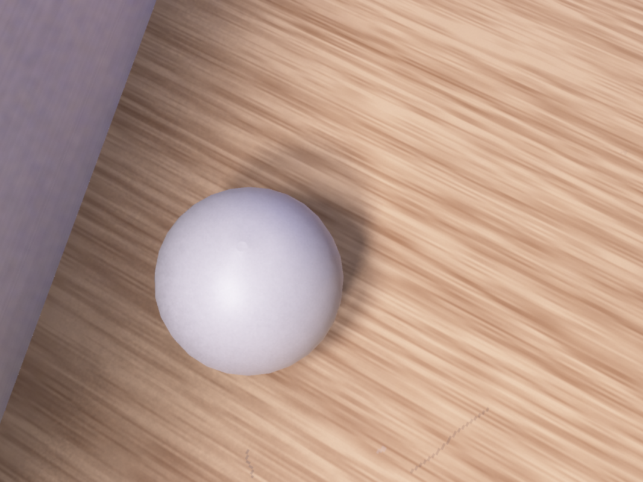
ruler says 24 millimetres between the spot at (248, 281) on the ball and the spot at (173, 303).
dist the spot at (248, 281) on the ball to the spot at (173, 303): 24 millimetres
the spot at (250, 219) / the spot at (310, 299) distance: 27 millimetres
